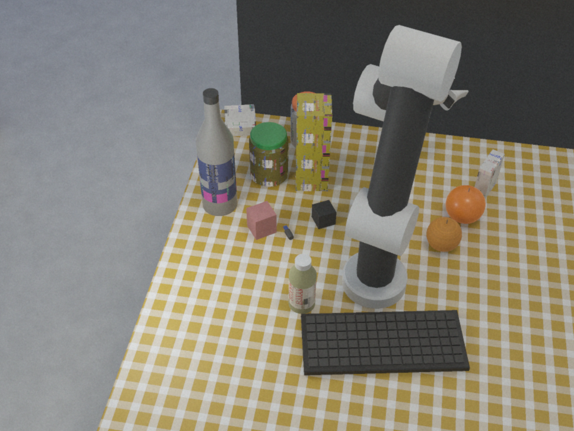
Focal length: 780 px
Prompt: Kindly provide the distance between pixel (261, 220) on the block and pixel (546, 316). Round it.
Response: about 0.6 m

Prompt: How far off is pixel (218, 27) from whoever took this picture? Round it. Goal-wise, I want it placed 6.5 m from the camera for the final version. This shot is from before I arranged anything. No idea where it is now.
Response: about 3.3 m

